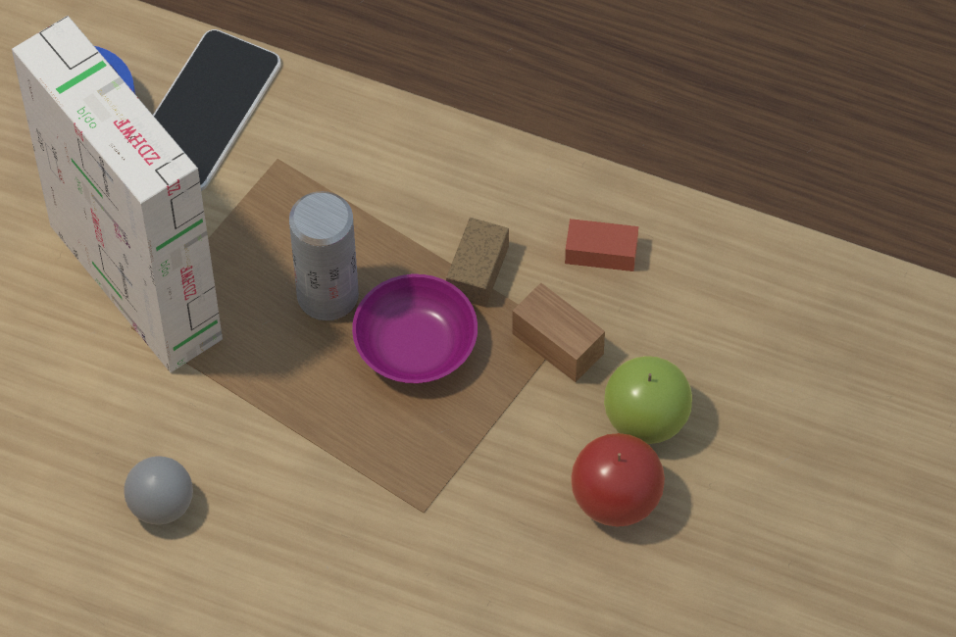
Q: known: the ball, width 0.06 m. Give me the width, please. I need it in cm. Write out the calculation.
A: True size ≈ 6.0 cm, as given
Answer: 6.0 cm
